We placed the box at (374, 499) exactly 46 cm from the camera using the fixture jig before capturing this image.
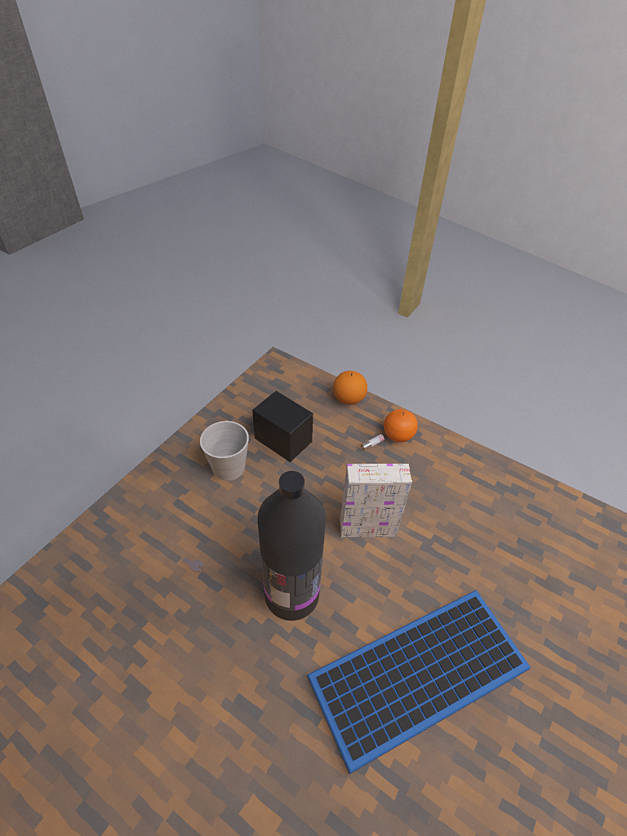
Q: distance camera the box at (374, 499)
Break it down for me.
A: Distance = 46.0 cm (as stated)
Answer: 46.0 cm
